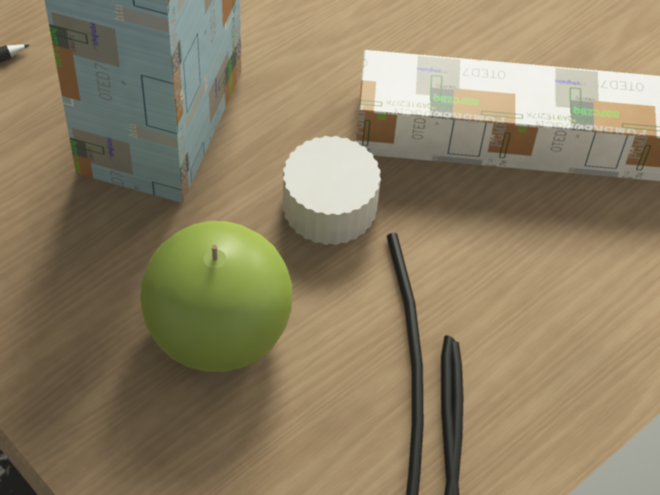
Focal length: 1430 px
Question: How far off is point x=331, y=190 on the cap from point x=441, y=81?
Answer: 9 cm.

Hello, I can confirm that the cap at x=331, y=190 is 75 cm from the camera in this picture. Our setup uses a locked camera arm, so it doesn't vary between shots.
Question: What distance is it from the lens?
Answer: 75 cm.

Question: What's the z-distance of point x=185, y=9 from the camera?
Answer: 67.6 cm.

